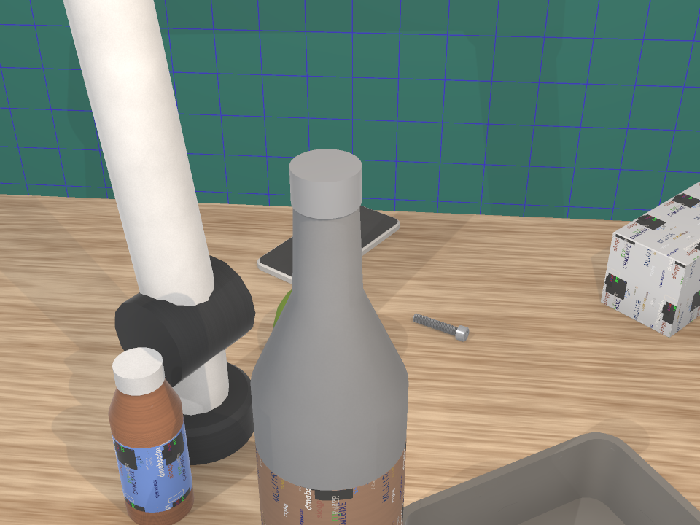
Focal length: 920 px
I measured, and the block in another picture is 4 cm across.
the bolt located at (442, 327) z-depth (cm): 77.1
